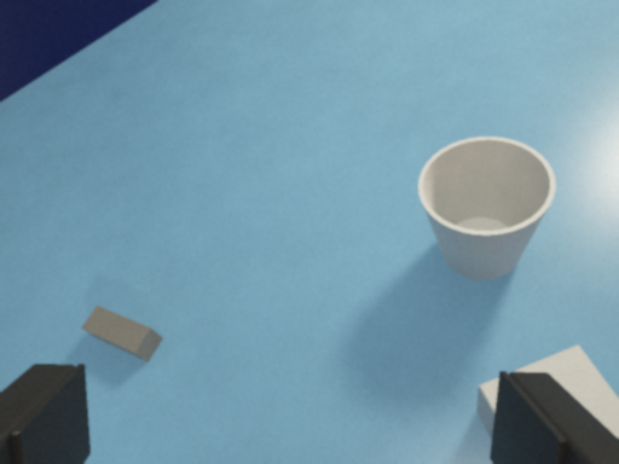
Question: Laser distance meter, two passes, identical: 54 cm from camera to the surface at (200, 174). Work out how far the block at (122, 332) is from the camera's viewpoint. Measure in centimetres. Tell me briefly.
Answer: The camera is 41 cm from the block at (122, 332).

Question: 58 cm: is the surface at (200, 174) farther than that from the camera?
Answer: No

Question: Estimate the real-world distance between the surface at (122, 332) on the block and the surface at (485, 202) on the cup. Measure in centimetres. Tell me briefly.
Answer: I get 33 cm.

